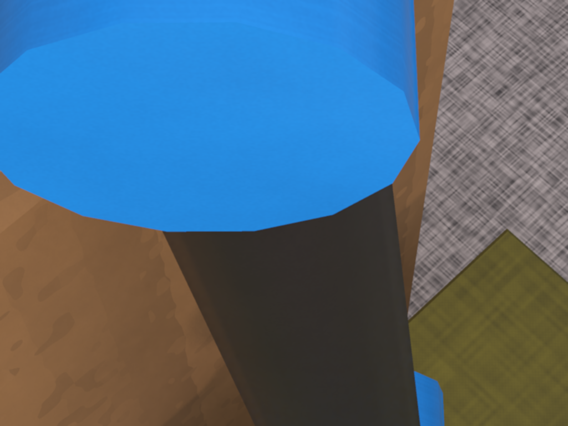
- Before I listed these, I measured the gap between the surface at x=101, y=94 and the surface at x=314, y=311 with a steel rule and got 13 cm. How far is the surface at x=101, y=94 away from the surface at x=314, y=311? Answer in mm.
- 130mm
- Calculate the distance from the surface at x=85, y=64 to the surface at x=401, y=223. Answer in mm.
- 682mm
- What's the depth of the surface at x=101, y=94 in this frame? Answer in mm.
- 219mm
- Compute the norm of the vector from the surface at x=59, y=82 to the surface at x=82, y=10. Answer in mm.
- 15mm
